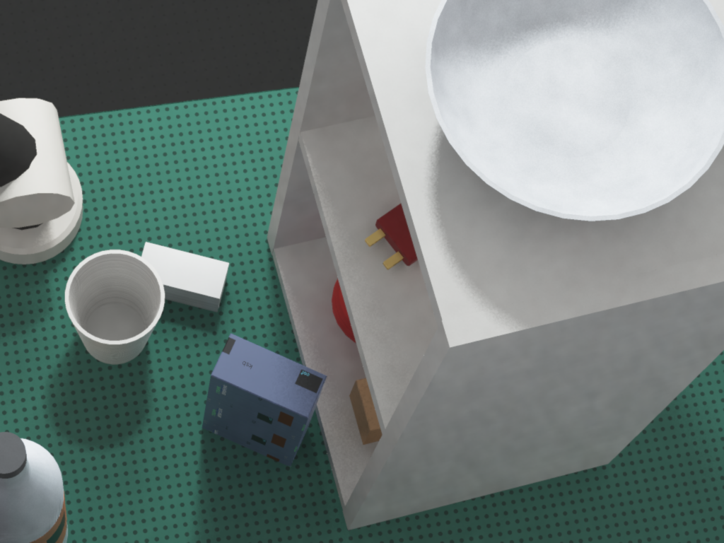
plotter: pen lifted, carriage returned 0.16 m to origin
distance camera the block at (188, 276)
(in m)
1.8

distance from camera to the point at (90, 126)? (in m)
1.88

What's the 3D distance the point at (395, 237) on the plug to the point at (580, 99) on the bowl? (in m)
0.28

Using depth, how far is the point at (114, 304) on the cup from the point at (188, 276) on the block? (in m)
0.07

